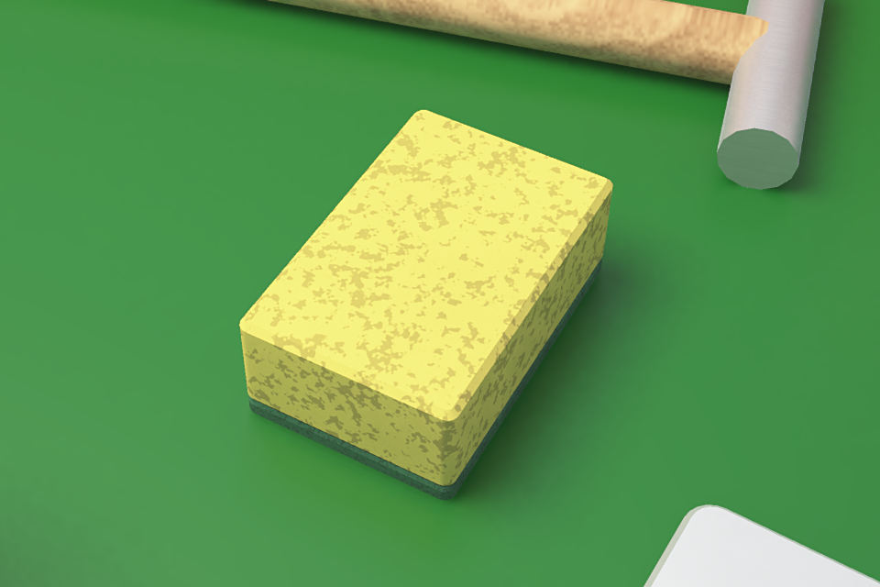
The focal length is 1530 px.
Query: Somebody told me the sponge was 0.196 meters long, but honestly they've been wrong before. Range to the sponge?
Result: 0.429 meters
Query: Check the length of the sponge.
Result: 0.11 meters
